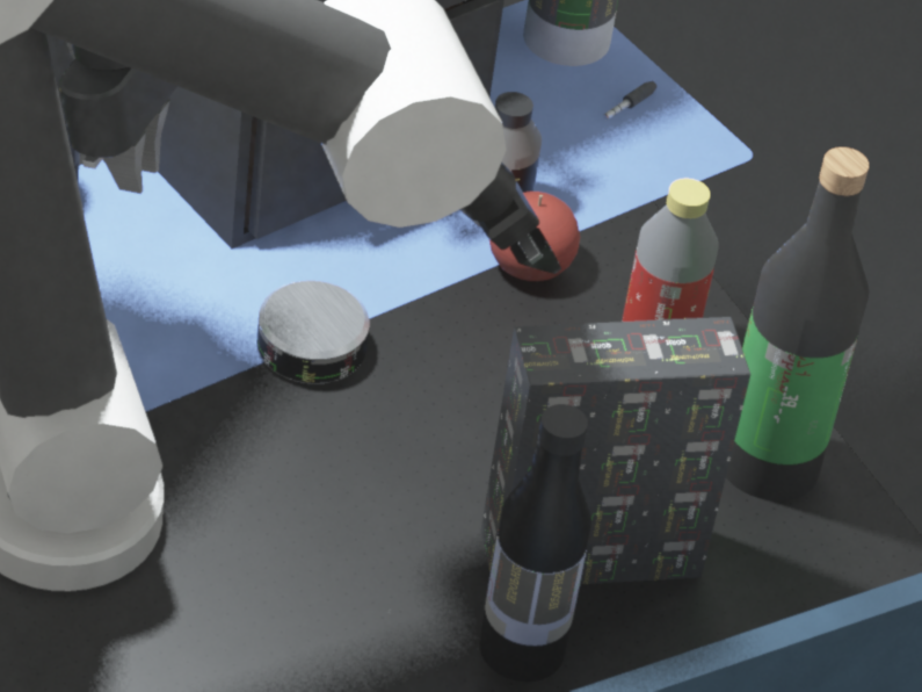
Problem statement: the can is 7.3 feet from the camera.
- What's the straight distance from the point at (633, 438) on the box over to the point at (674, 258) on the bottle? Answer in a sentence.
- Taking depth into account, the point at (633, 438) on the box and the point at (674, 258) on the bottle are 0.7 feet apart.
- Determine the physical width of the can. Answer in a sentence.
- The can measures 0.3 feet across.
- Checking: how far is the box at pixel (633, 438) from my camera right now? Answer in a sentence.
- The box at pixel (633, 438) has a depth from the camera of 6.6 feet.
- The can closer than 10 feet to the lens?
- yes
